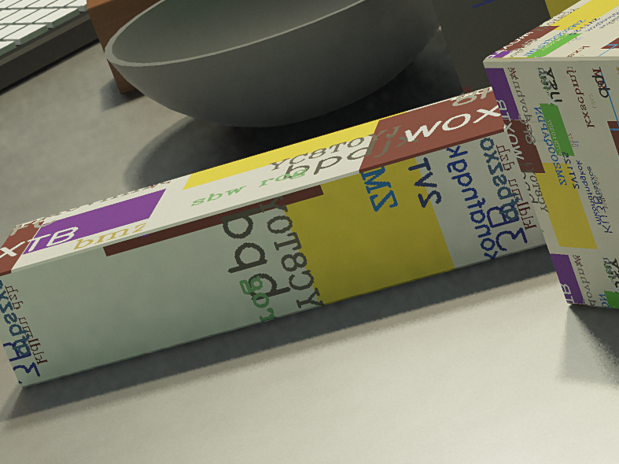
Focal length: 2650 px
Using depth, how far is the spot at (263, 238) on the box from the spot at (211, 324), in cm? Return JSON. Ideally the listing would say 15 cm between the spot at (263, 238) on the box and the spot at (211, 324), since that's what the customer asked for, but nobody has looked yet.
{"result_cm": 3.4}
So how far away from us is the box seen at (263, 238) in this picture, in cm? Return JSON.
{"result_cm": 80}
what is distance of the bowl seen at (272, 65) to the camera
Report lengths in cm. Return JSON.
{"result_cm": 95.9}
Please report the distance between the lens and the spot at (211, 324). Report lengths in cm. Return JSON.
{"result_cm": 81.4}
